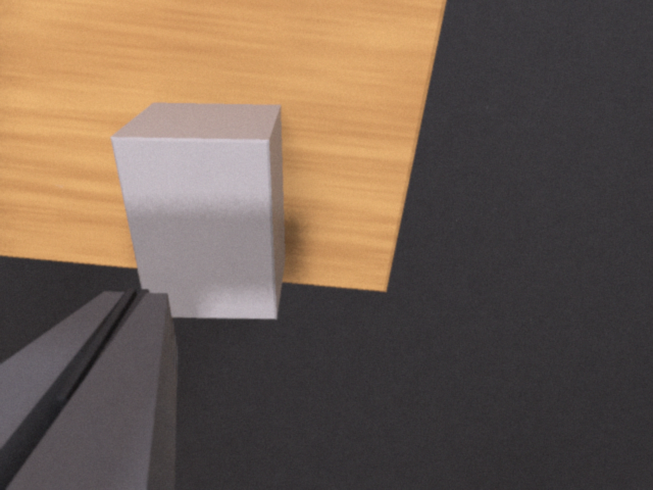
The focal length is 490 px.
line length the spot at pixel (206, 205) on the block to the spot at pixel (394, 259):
83.2 cm
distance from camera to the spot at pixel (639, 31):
78 cm
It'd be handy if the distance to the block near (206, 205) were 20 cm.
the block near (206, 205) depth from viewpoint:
18.2 cm
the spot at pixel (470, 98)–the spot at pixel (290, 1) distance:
70.7 cm
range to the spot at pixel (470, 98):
83.3 cm
